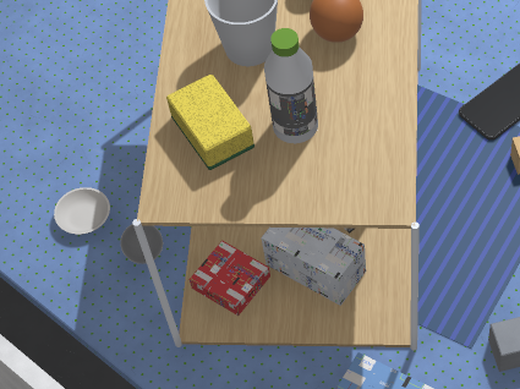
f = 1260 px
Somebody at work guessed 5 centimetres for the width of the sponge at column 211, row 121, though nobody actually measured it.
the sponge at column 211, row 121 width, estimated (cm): 7
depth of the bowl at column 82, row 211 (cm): 182
